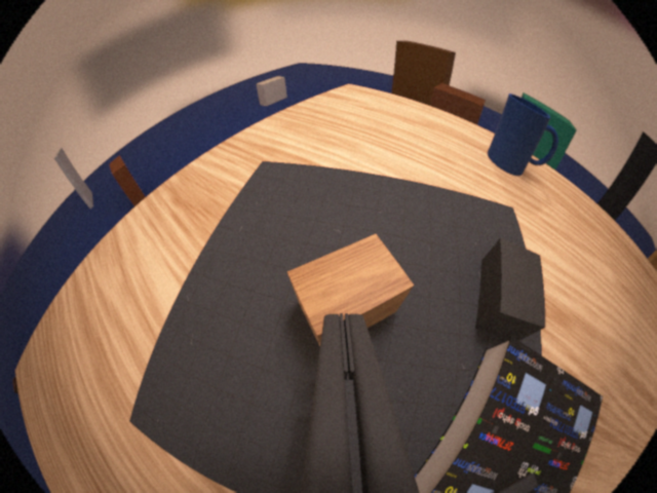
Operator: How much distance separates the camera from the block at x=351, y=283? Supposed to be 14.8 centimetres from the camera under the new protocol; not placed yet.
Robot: Approx. 13.2 centimetres
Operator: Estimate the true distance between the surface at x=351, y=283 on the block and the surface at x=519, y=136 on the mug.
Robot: Approx. 32.6 centimetres
